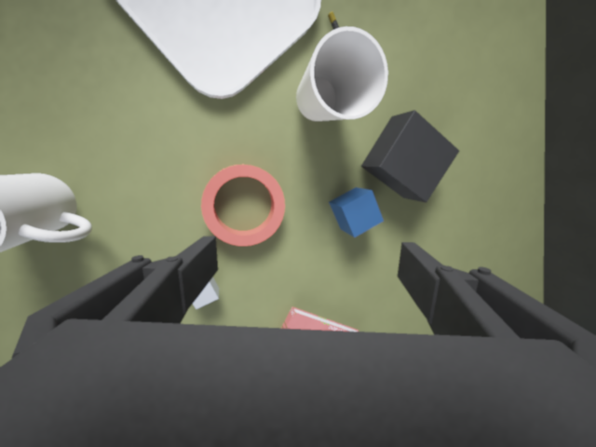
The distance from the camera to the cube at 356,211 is 0.354 m.
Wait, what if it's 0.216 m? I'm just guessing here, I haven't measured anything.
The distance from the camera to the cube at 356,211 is 0.354 m.
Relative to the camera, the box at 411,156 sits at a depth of 0.351 m.
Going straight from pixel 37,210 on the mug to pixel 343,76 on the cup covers 0.35 m.
